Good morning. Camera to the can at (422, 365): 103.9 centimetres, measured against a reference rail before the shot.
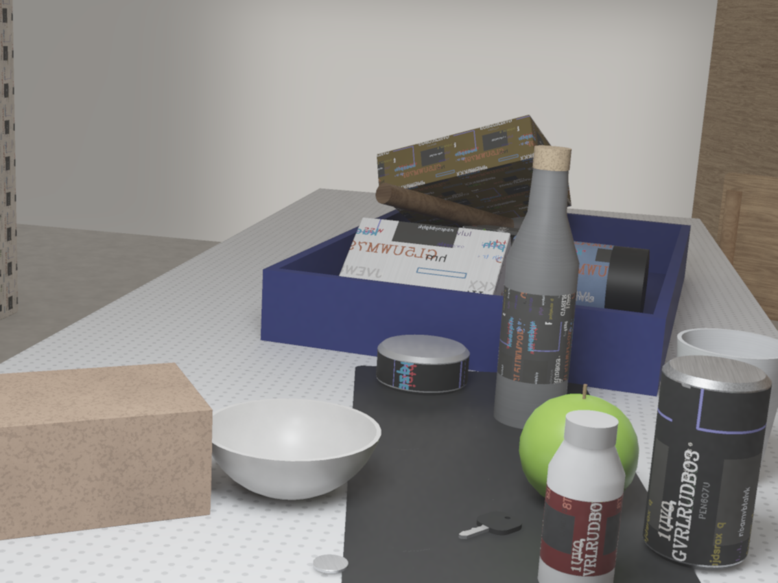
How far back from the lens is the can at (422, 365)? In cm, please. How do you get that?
Depth ≈ 103.9 cm, as given
There's nothing to calculate: the depth is 103.9 cm.
